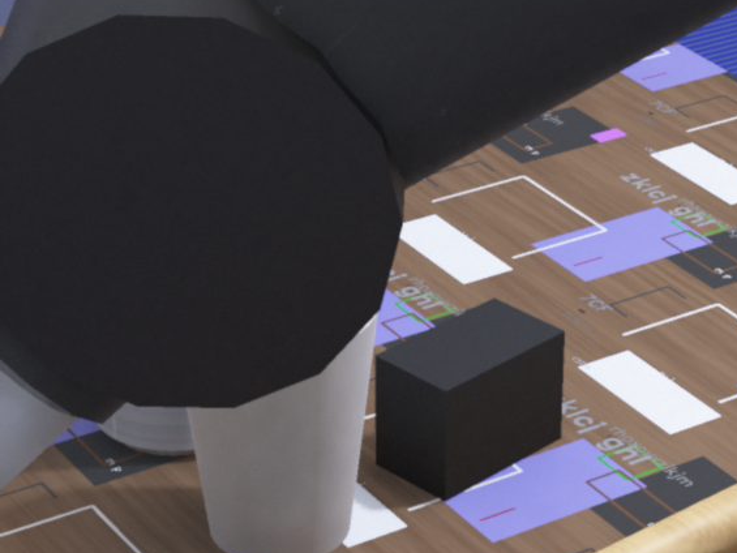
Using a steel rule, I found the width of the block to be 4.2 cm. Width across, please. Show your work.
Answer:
Physical span ~ 4.2 cm (your figure)
No estimate is needed, so the answer is 4.2 cm.
